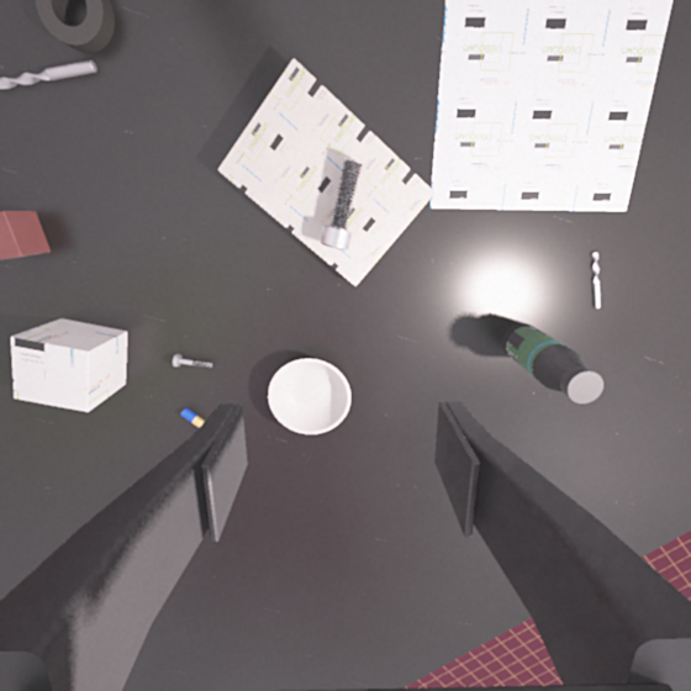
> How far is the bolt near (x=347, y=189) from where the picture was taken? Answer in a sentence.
The depth is 0.375 m.
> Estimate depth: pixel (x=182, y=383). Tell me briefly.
0.494 m.
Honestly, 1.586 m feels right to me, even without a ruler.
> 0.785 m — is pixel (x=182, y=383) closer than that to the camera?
Yes
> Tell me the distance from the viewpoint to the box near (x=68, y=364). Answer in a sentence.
That's 0.406 m.
